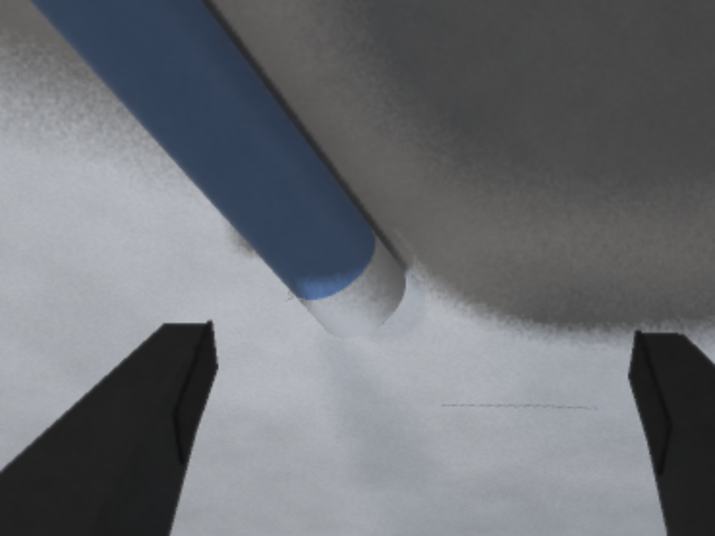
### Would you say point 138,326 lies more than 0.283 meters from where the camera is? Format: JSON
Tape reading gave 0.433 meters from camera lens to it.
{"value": true}

